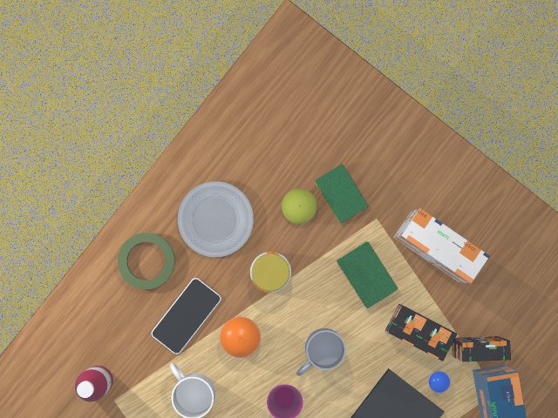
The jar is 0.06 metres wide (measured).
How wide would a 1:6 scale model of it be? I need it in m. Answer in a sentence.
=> Going by the figure you gave, it's 0.01 metres.
